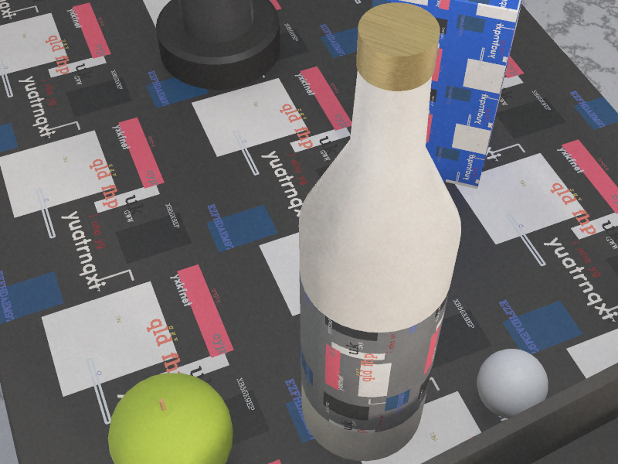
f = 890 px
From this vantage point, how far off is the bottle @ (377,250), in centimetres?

39 centimeters

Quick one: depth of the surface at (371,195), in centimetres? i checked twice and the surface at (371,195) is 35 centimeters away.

35 centimeters

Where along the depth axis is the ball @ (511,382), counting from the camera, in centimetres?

50 centimeters

